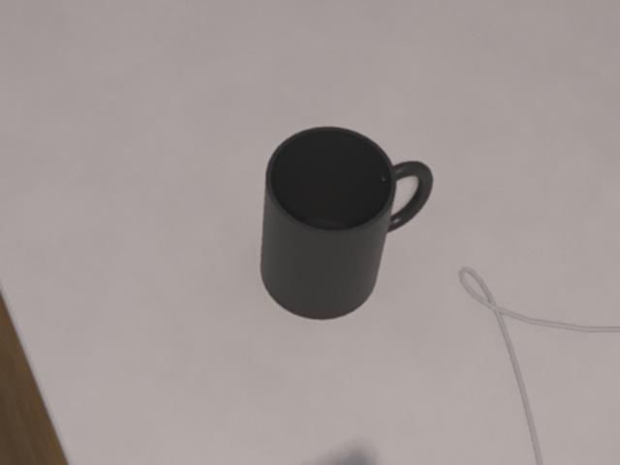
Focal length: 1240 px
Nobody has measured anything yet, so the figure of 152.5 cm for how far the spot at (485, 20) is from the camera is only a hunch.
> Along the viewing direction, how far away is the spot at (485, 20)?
95.5 cm
